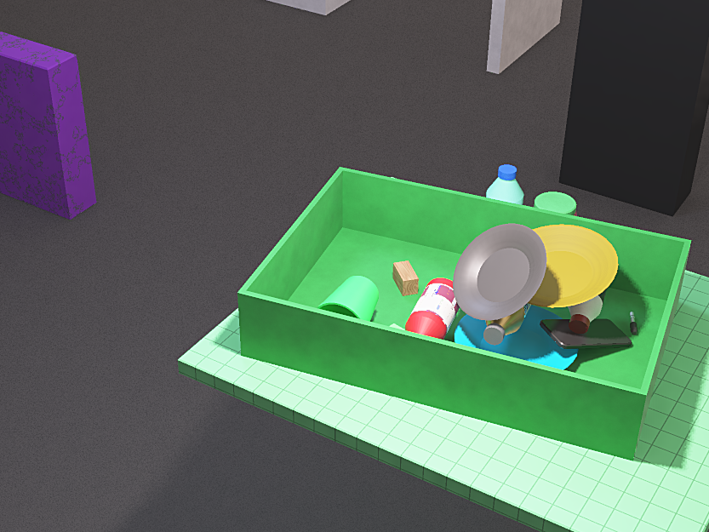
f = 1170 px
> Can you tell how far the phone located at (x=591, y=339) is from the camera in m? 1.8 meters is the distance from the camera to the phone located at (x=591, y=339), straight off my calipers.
1.8 m
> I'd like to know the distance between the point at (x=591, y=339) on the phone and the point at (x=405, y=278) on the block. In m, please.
0.32 m
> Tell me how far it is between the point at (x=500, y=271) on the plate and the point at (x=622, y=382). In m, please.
0.25 m
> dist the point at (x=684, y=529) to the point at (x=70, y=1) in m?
3.99 m
